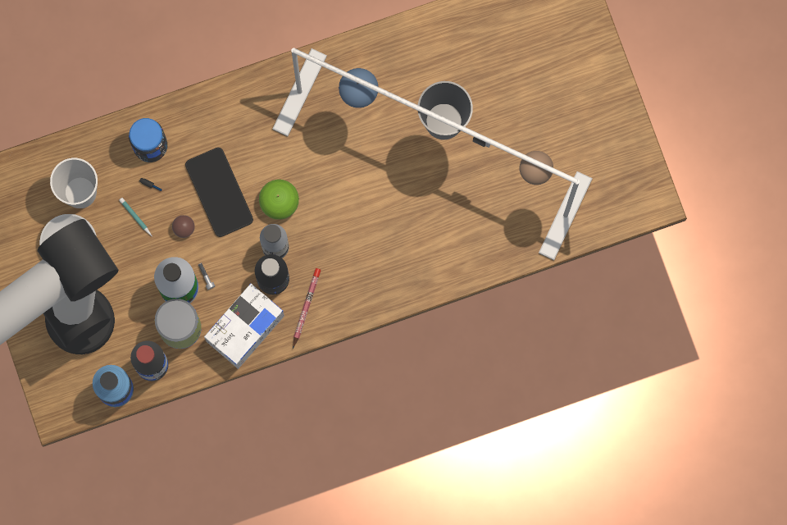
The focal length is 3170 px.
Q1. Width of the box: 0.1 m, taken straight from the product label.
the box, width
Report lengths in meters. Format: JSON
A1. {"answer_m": 0.1}

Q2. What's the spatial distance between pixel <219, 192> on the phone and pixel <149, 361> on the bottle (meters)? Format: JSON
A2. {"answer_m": 0.46}

